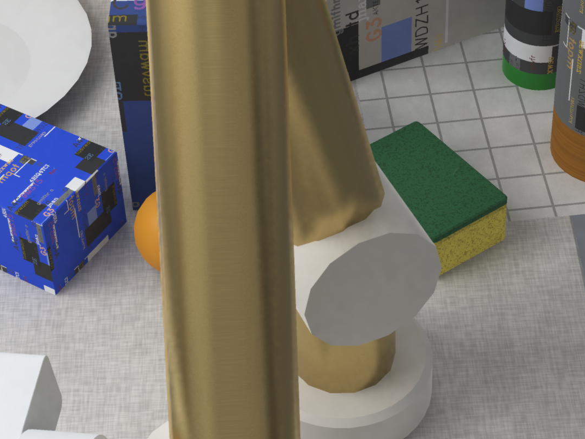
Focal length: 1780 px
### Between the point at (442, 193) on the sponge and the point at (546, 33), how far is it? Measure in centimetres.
Roughly 16.7cm

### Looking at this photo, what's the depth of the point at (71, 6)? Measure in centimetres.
Roughly 133.1cm

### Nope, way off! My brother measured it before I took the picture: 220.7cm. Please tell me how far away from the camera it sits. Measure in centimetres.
220.7cm

